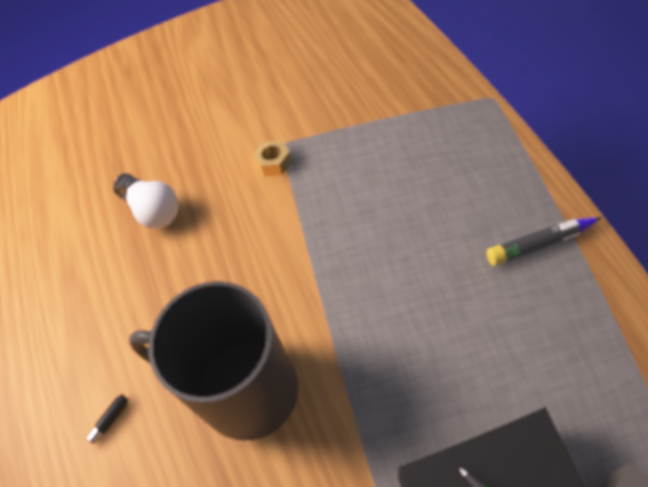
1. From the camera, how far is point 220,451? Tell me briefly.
42.8 cm, roughly.
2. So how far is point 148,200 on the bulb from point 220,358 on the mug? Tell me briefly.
16.4 cm or so.
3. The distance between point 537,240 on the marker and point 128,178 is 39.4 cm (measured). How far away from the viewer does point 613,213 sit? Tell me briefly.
126.9 cm from the camera.
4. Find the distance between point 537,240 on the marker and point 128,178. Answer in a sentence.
No need to estimate: it's 39.4 cm.
